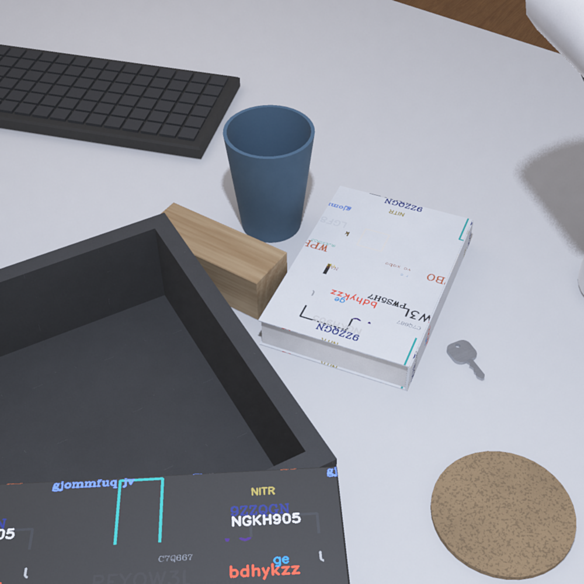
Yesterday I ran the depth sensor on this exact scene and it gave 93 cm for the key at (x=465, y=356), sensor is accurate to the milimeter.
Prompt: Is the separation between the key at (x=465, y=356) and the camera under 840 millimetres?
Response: no

